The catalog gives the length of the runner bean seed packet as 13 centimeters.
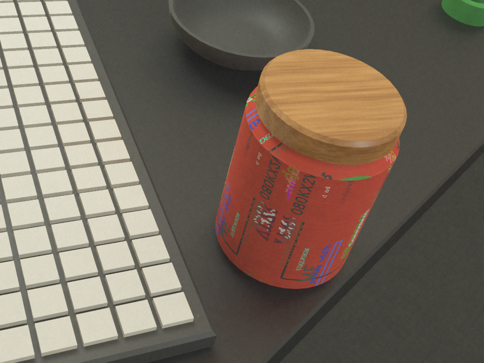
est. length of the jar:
12.8 centimeters
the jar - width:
7.6 centimeters
